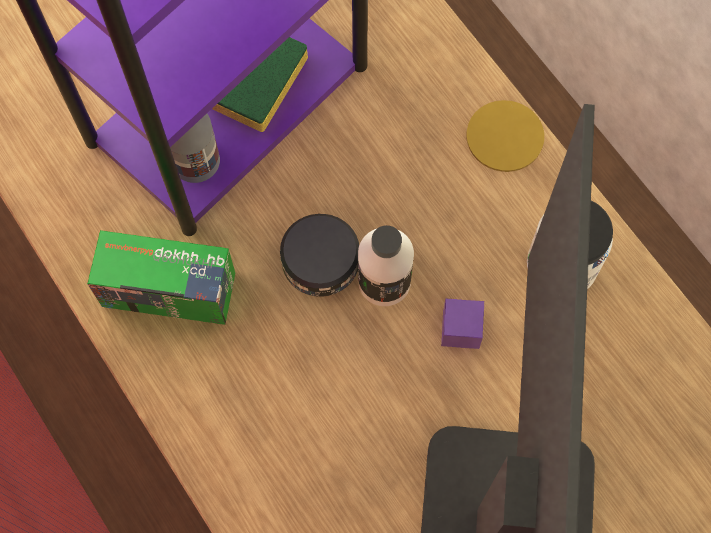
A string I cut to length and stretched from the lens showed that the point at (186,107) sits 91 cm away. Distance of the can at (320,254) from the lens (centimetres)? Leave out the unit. 101.2
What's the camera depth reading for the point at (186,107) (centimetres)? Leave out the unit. 91
